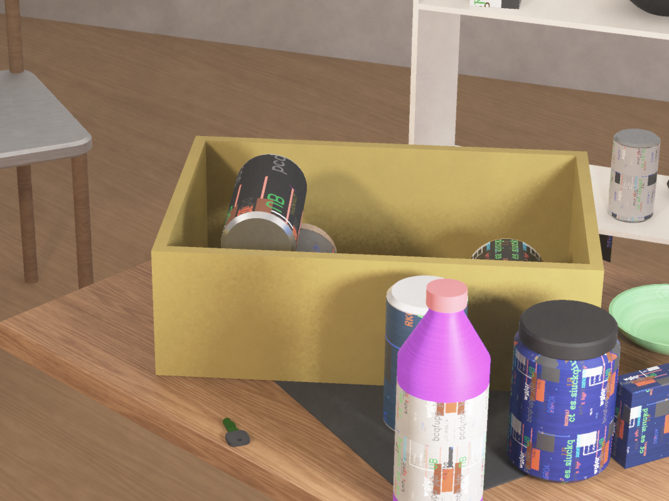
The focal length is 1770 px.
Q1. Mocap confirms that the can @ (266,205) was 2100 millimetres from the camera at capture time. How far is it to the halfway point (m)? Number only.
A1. 1.05

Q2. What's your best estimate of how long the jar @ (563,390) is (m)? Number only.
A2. 0.2

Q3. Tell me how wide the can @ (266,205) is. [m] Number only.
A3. 0.09

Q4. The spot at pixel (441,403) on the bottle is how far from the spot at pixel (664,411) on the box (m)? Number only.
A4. 0.31

